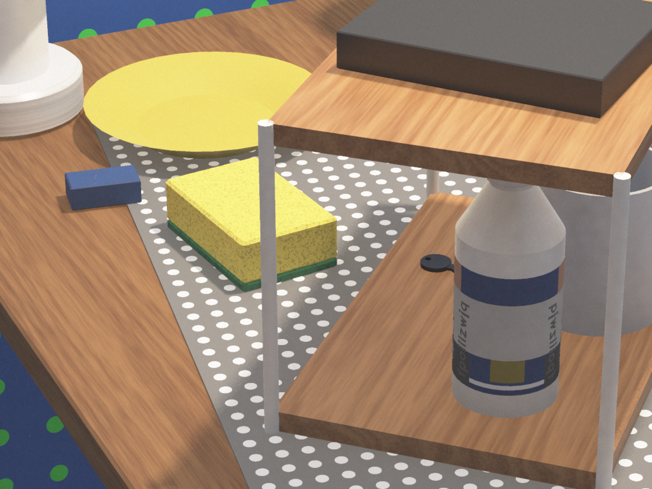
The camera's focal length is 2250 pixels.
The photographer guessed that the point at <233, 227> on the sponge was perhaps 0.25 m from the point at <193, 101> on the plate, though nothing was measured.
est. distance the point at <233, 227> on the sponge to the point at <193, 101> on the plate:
0.28 m.
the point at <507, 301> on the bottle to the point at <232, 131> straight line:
0.46 m.
